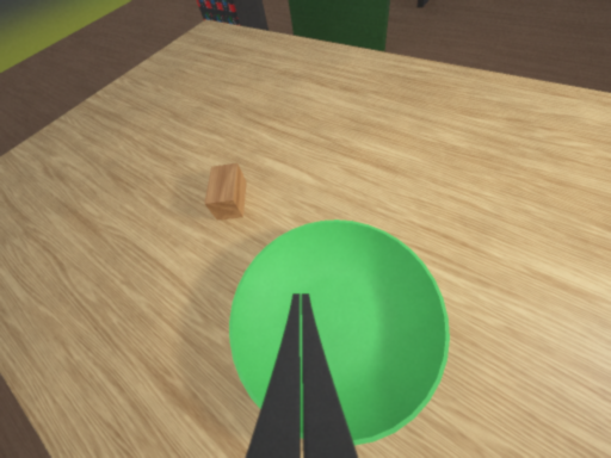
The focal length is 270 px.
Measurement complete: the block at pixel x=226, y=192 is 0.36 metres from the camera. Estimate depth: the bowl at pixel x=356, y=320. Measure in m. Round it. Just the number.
0.29

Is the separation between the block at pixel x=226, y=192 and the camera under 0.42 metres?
yes

